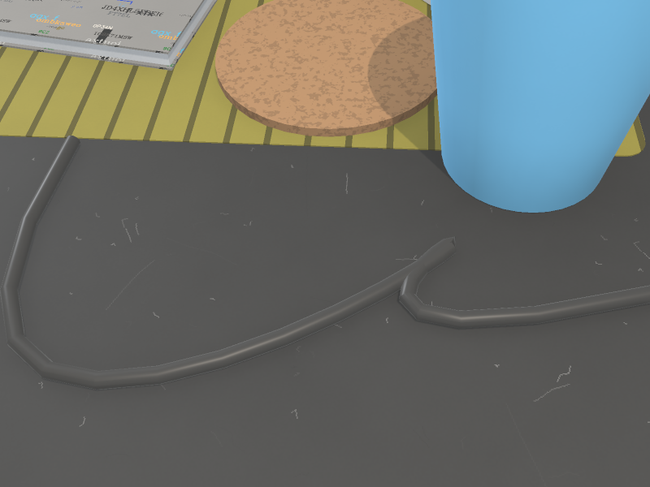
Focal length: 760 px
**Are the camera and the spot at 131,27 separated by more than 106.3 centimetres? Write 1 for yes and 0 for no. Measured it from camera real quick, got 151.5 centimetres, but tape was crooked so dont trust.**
0.

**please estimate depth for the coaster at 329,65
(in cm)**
32.2 centimetres, roughly.

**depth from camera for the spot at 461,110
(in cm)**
Approximately 24.7 centimetres.

